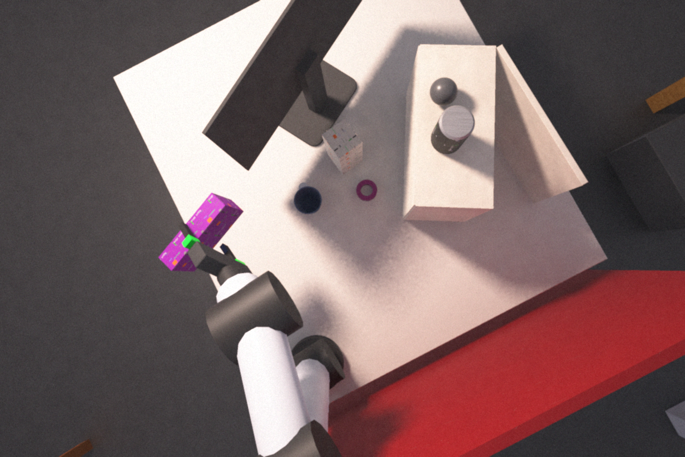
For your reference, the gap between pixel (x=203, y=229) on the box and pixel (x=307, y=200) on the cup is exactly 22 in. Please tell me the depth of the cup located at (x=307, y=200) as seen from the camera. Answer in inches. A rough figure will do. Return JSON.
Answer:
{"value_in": 70}
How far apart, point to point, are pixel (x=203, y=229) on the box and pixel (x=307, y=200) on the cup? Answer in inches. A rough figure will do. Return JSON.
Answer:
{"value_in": 22}
